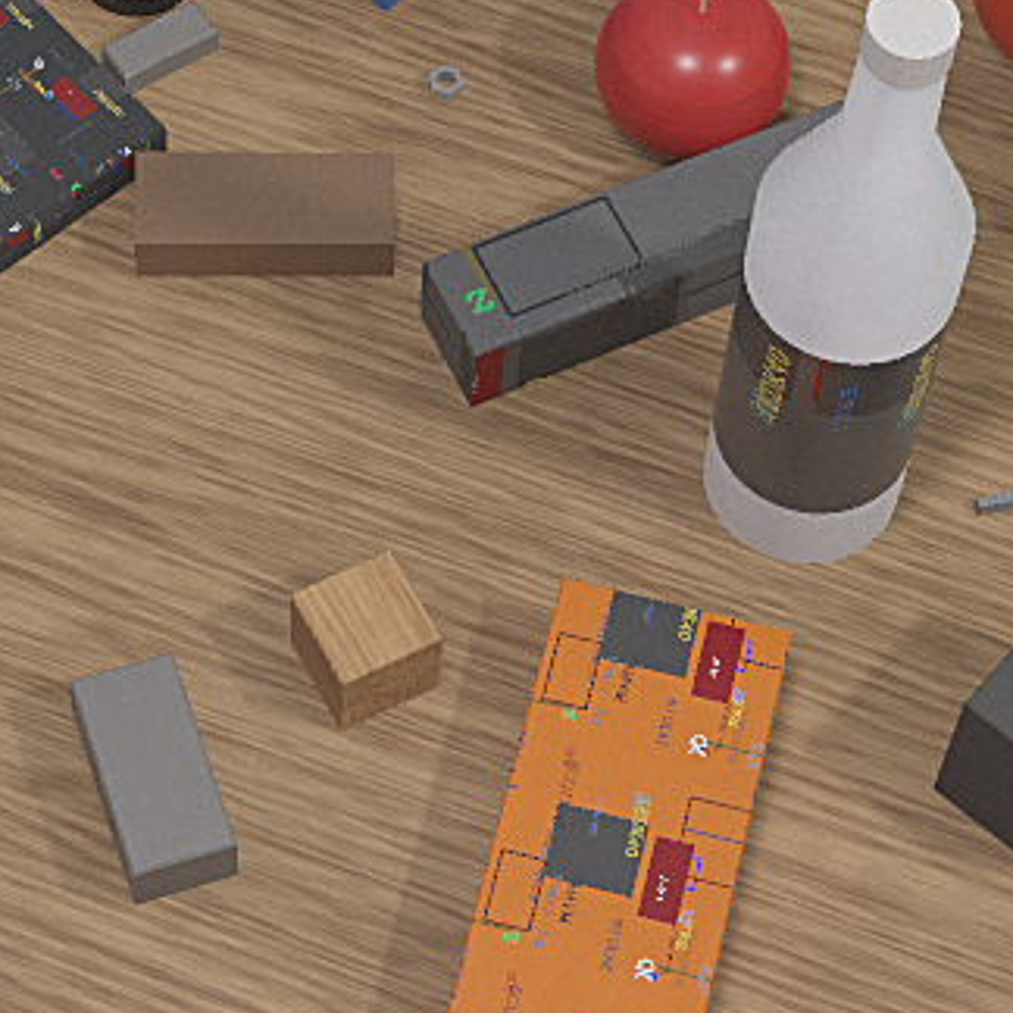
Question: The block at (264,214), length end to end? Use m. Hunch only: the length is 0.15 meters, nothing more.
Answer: 0.1 meters

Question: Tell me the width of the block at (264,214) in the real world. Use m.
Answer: 0.05 meters

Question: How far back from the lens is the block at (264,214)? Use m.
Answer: 1.48 meters

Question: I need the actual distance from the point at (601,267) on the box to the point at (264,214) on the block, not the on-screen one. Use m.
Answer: 0.14 meters

